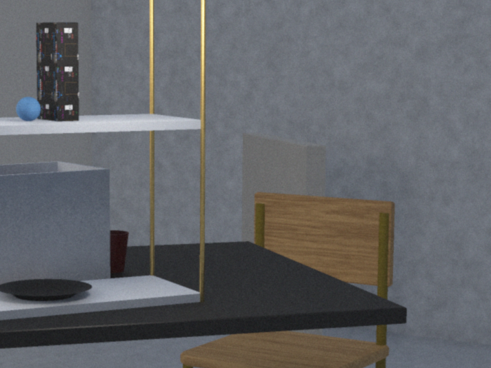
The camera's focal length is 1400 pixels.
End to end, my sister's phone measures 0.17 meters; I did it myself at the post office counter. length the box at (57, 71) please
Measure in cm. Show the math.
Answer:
Depth ~ 244.5 cm
Edge pixels: (57, 22), (58, 120)
Apparent span = sqrt((58 - 57)**2 + (120 - 22)**2) = 98 px
Real span = depth * apparent span / focal length = 244.5 * 98 / 1400 = 17.1 cm
